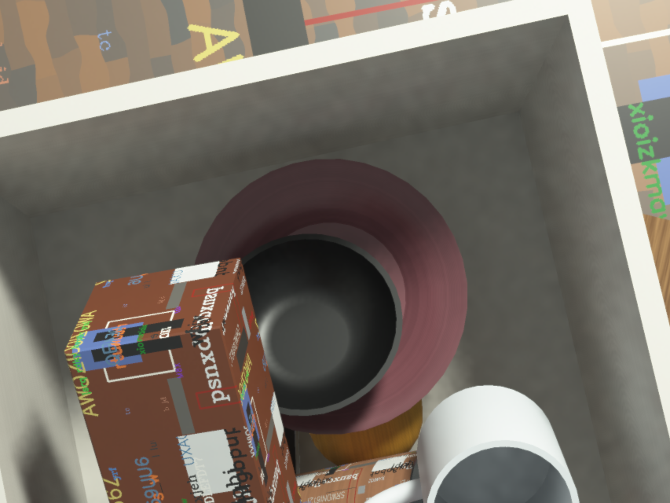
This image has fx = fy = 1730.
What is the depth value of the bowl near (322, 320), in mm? 877 millimeters
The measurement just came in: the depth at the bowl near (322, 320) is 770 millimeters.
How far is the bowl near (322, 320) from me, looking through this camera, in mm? 770 millimeters
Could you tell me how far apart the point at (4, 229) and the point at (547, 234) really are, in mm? 260 millimeters
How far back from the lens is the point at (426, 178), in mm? 843 millimeters
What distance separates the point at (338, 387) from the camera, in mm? 754 millimeters
